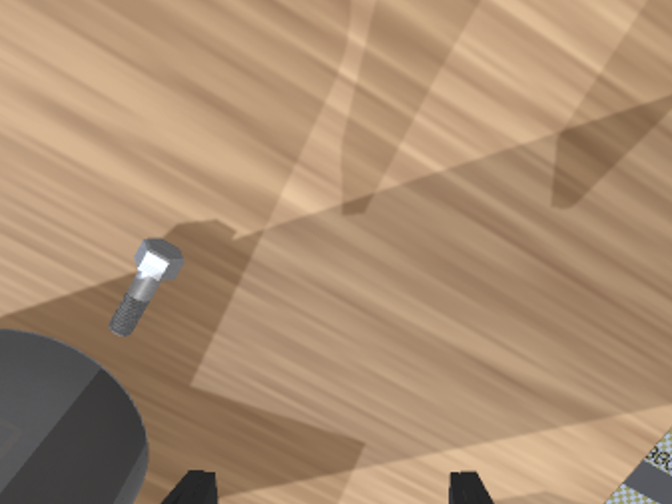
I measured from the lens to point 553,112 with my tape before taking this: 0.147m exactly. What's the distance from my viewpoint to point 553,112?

0.147m

